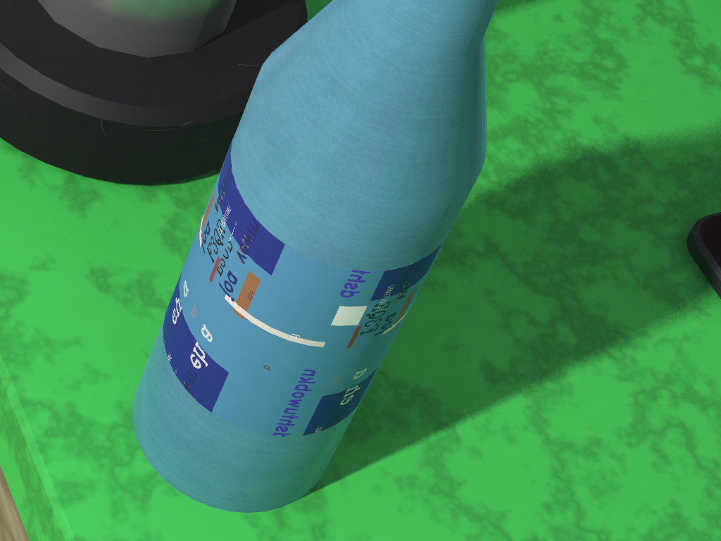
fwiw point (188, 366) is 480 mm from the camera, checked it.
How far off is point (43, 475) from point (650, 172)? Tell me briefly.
198 mm
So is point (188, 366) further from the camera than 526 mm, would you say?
no
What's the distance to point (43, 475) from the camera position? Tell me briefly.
The depth is 499 mm.
